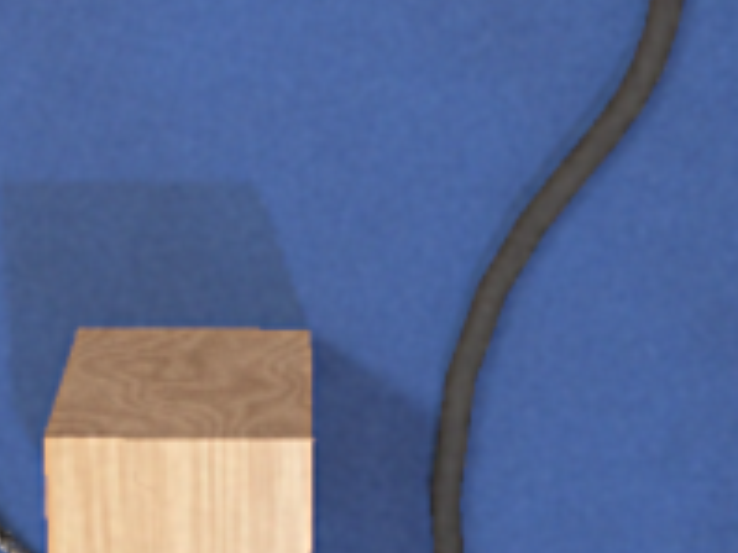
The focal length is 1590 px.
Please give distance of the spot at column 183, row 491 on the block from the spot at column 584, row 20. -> approximately 10.4 centimeters
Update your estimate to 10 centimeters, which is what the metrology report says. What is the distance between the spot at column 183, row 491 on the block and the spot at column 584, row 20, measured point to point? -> 10 centimeters
